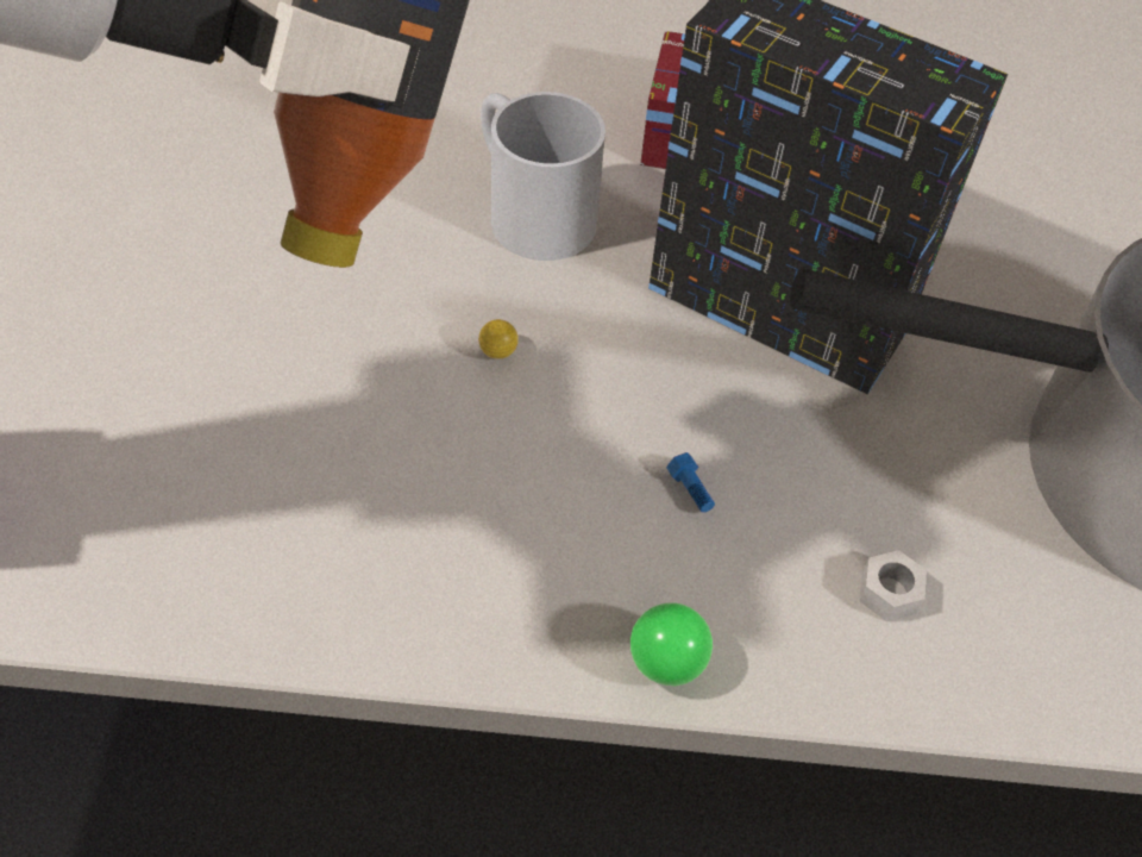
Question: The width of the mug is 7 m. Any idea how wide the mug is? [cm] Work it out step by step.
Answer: 7 m can't be right, so I'll go by the picture.
Distance ≈ 81.8 cm
Edge pixels: (491, 176), (601, 176)
Size in the image = 601 - 491 = 110 px
Focal length ≈ 1280 px
Real size = distance * size in the image / focal length = 81.8 * 110 / 1280 = 7.0 cm
